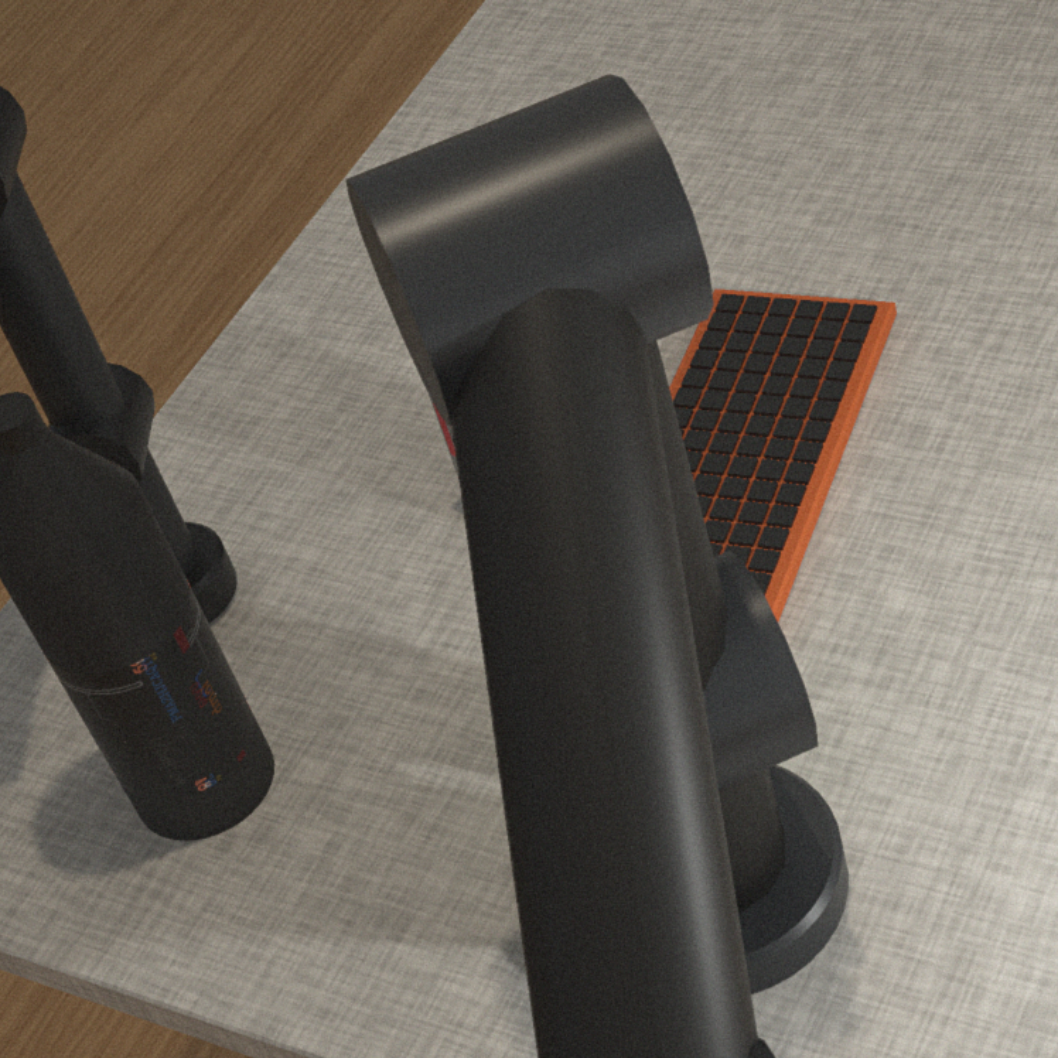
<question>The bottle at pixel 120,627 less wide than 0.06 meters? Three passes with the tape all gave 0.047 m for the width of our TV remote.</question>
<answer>No</answer>
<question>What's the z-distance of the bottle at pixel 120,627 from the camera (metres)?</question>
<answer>1.21 meters</answer>
